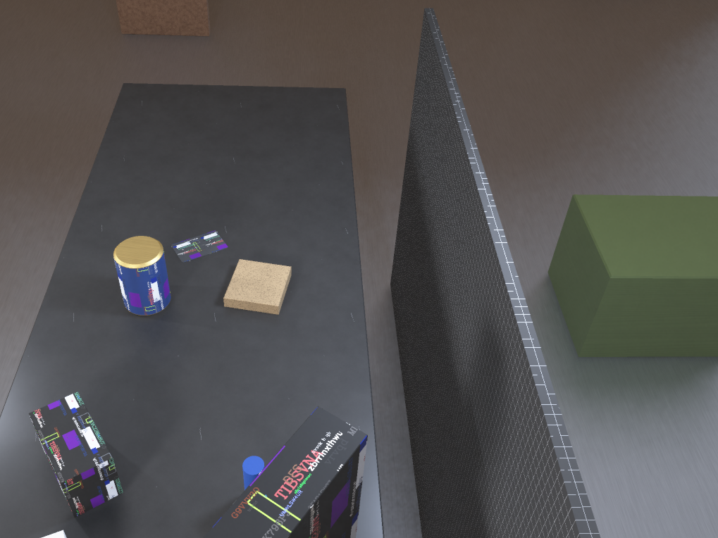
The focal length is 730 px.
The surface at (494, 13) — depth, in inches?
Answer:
146.6 inches
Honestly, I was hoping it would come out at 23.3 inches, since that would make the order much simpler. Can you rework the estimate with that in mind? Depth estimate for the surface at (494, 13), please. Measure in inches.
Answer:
146.6 inches
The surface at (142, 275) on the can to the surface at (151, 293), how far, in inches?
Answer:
1.7 inches
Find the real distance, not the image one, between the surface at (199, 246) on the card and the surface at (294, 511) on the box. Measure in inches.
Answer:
27.4 inches
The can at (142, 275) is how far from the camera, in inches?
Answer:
43 inches
